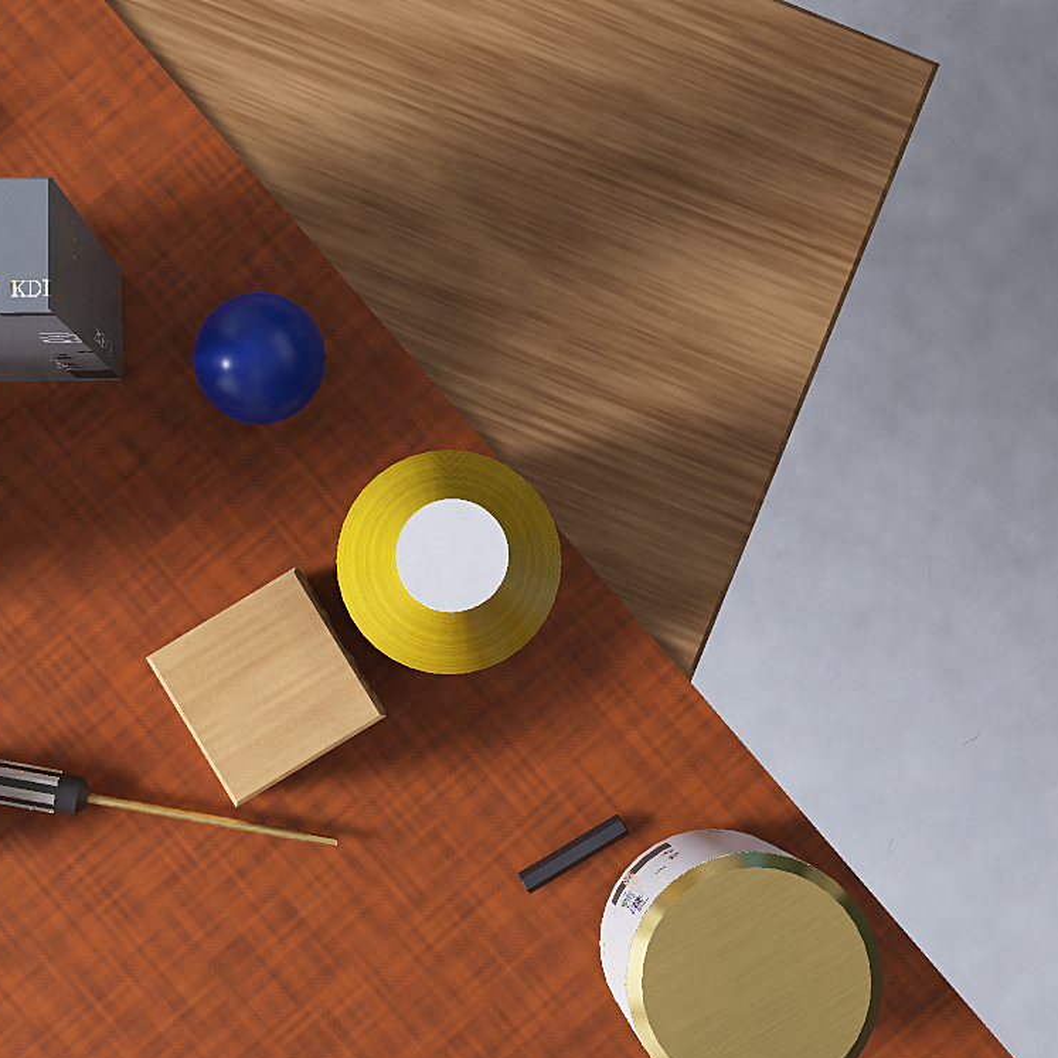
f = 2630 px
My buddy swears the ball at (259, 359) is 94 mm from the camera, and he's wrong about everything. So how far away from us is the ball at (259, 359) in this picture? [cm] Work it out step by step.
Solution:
Actual size: about 4.2 cm
Edges: (212, 311), (305, 404)
Size in pixels = sqrt((305 - 212)^2 + (404 - 311)^2) = 132 px
Distance = focal length * actual size / size in pixels = 2630 * 4.2 / 132 = 83.7 cm
